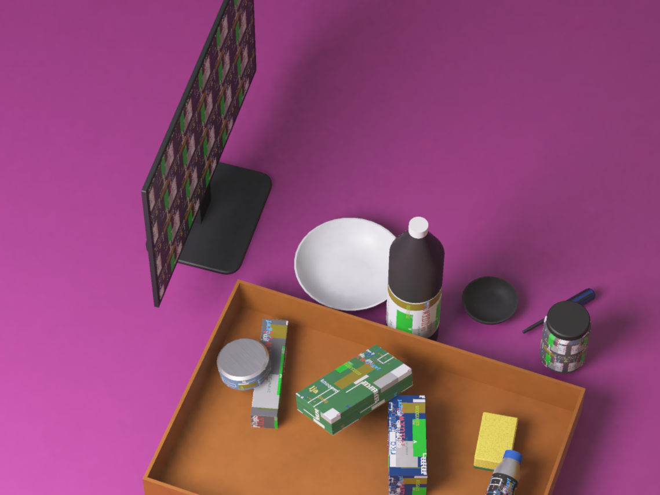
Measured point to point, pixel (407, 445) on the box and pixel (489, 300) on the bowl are 36 cm apart.
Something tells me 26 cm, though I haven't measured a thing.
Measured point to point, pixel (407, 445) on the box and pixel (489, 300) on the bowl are 36 cm apart.
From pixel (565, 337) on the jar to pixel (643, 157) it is 49 cm.
